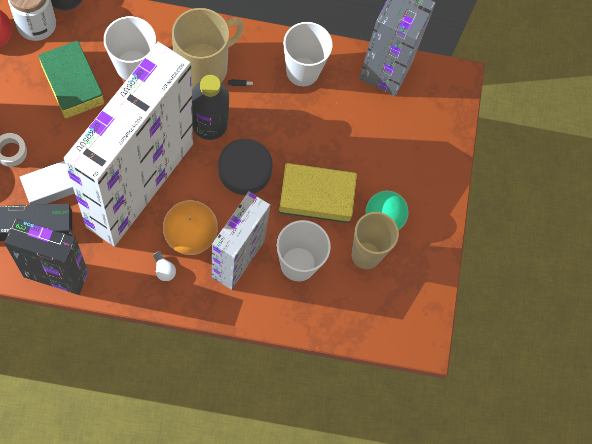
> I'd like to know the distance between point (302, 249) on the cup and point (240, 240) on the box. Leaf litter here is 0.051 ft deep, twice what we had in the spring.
0.7 ft.
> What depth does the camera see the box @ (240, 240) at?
5 ft.
